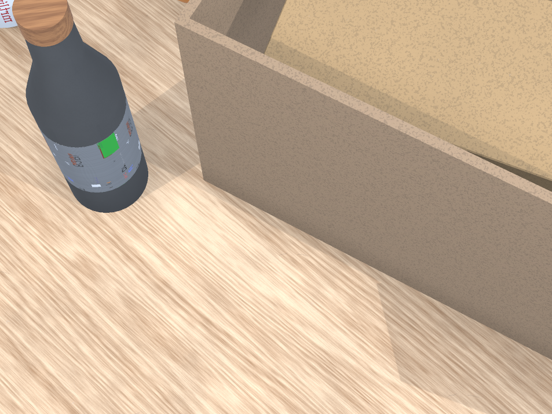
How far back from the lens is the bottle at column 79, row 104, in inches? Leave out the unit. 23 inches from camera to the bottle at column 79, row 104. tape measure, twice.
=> 23
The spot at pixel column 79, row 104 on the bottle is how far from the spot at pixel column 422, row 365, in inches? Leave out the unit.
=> 11.6
